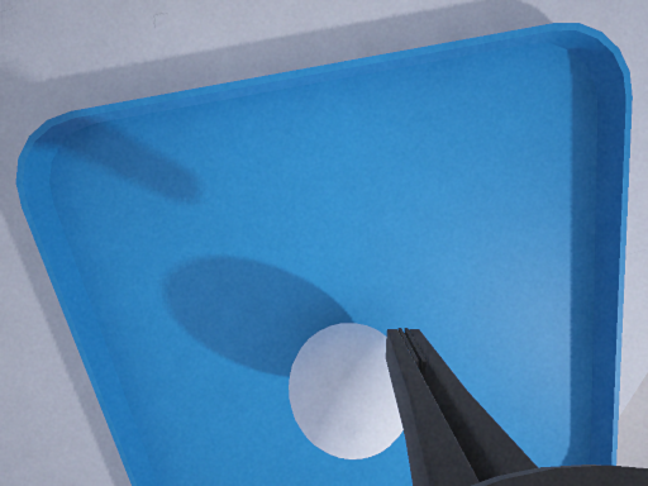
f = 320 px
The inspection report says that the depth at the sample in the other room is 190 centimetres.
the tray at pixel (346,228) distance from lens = 18.9 centimetres
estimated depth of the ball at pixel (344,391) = 14.3 centimetres
